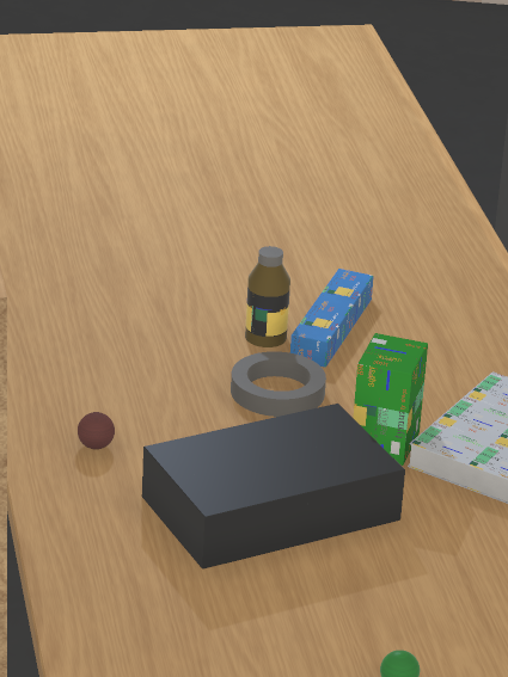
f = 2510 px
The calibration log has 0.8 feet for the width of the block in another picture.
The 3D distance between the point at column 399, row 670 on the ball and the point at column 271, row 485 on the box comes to 1 foot.
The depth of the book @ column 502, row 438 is 9.4 feet.
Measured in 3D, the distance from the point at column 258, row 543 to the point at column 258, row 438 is 0.5 feet.
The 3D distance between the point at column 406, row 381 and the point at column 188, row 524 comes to 1 foot.
